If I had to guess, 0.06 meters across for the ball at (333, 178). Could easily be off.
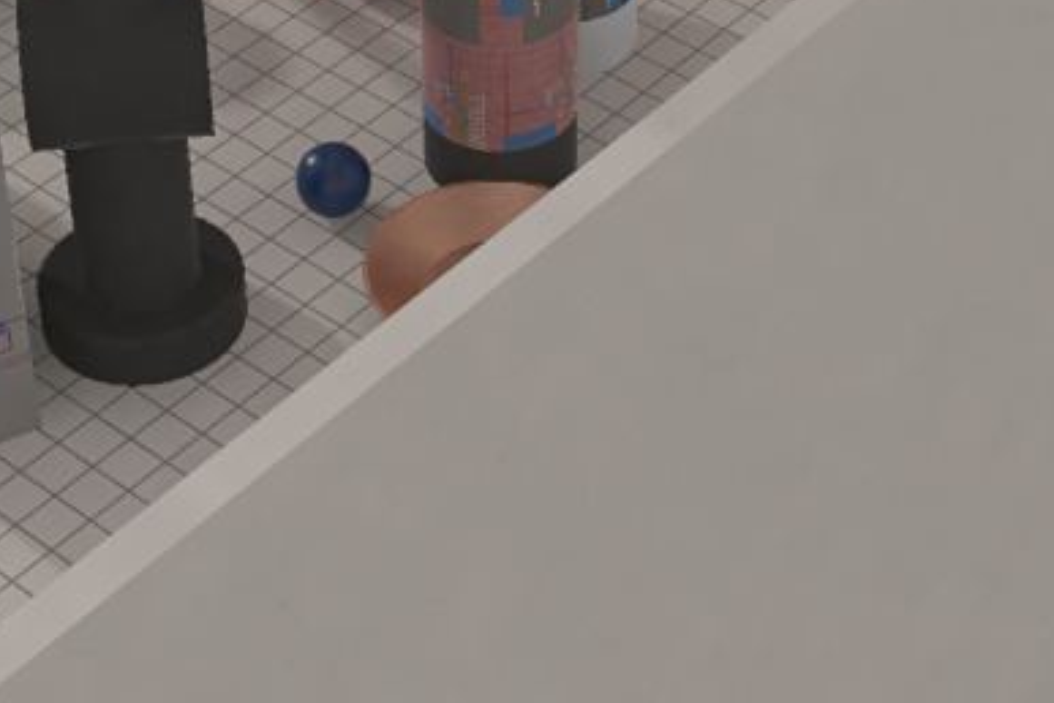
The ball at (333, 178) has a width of 0.04 meters.
